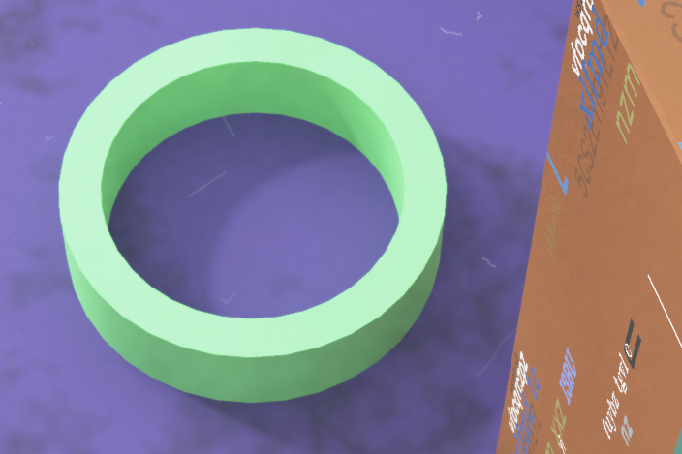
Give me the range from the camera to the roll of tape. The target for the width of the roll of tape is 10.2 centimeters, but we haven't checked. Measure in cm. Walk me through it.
True size ≈ 9.5 cm
Edges: (60, 200), (442, 230)
Apparent size = √((442 − 60)² + (230 − 200)²) = 383 px
Focal length ≈ 2320 px
Distance from the camera = focal length × true size / apparent size = 2320 × 9.5 / 383 = 57.5 cm
